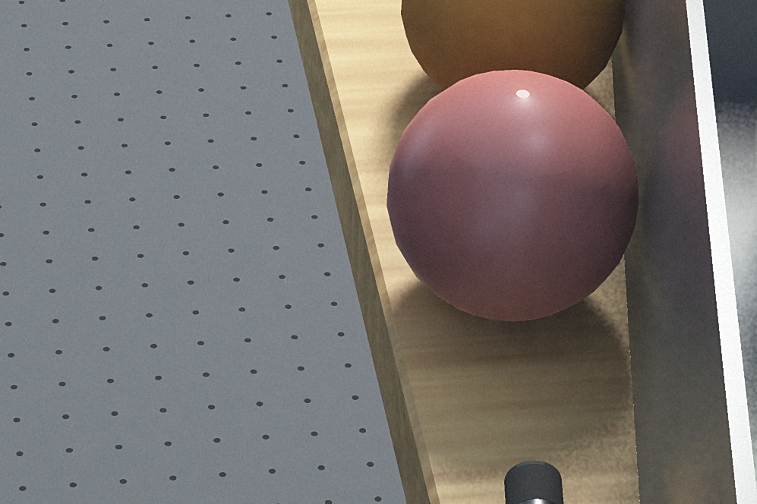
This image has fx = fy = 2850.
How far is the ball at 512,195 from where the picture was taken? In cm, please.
72 cm
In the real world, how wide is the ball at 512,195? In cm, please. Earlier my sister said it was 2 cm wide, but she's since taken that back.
7 cm
